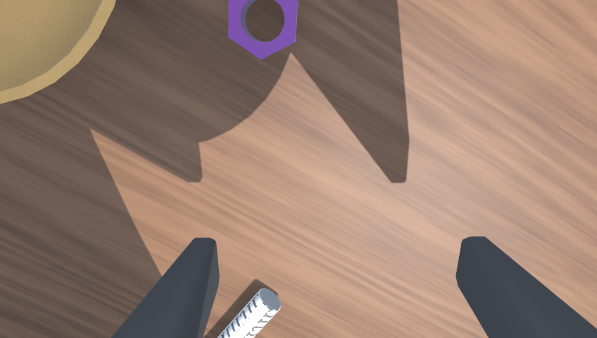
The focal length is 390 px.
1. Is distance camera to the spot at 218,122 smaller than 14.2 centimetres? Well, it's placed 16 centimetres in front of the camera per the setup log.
No
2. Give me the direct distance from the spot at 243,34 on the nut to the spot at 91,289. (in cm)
14.2 centimetres
